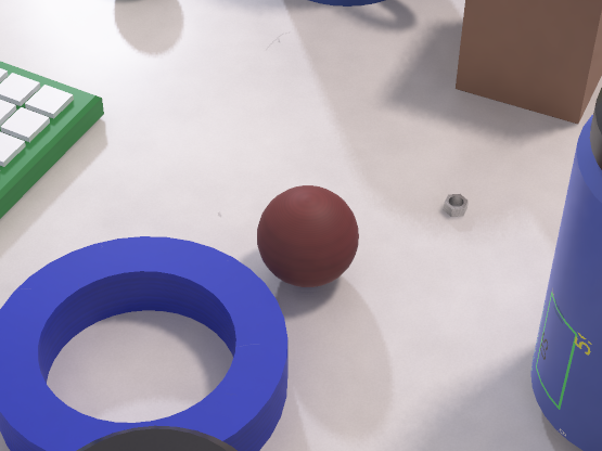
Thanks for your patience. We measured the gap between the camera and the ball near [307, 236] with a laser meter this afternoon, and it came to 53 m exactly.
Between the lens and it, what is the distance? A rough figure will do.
53 m can't be right. It looks like about 53 cm.
